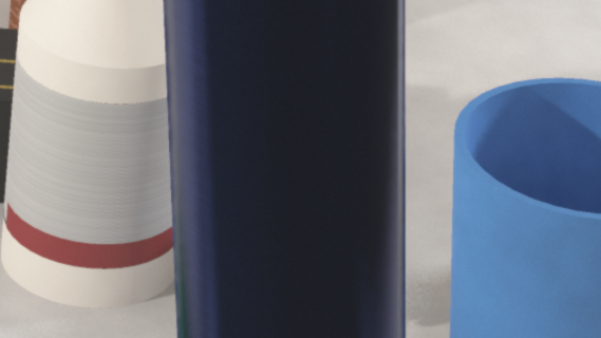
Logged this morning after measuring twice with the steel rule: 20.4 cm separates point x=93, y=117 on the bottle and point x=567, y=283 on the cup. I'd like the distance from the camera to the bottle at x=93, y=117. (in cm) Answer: The depth is 145.2 cm.
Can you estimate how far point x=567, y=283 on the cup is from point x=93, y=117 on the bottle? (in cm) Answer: Using the given value, 20.4 cm.
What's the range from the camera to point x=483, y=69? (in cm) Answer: Depth: 168.4 cm.
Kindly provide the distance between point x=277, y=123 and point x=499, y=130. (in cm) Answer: Straight line: 46.8 cm.
